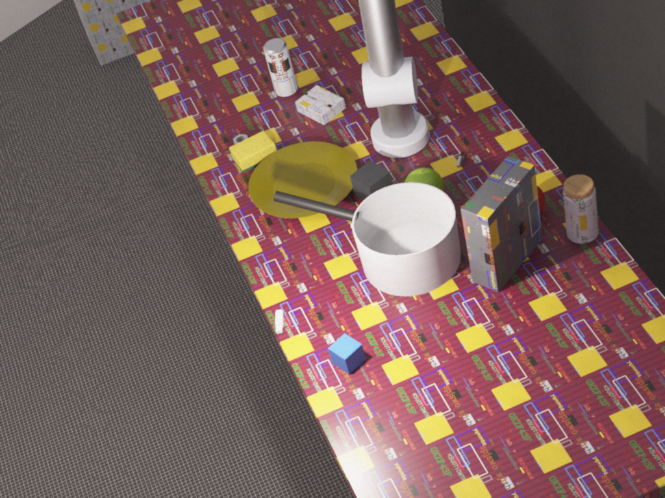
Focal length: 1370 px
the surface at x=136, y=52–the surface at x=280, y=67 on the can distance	0.5 m.
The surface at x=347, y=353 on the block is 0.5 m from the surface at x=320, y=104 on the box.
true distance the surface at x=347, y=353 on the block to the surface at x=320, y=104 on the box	0.5 m.
